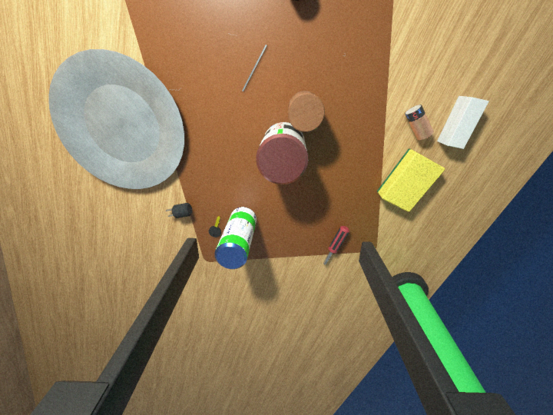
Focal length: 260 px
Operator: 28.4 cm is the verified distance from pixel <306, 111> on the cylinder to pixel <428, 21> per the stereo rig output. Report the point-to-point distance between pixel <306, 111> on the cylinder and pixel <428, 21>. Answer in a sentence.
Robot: From pixel <306, 111> on the cylinder to pixel <428, 21> it is 28.4 cm.
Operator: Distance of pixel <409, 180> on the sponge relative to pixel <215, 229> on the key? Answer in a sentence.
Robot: The straight-line distance between pixel <215, 229> on the key and pixel <409, 180> on the sponge is 49.1 cm.
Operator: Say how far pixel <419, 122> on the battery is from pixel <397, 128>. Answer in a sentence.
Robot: As the crow flies, pixel <419, 122> on the battery to pixel <397, 128> is 4.7 cm.
